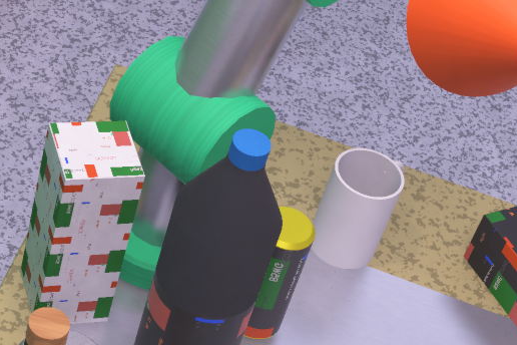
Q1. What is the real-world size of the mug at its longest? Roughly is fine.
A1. Roughly 12 cm at its longest.

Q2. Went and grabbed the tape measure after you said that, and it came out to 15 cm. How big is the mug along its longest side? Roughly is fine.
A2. It's 15 cm long.

